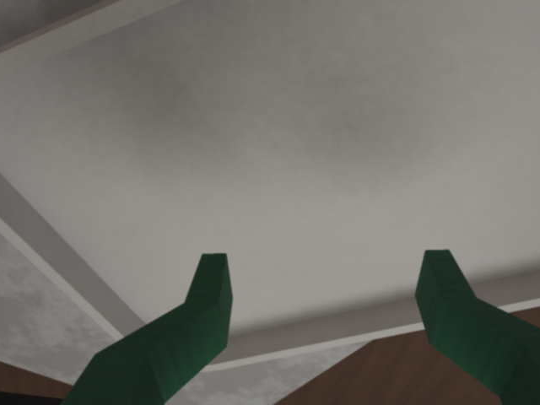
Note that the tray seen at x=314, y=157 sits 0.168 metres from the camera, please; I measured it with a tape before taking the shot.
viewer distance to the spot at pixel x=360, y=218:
0.186 metres
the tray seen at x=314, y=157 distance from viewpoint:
0.168 metres
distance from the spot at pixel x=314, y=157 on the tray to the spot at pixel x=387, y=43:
0.049 metres
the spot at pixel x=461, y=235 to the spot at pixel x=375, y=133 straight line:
0.068 metres
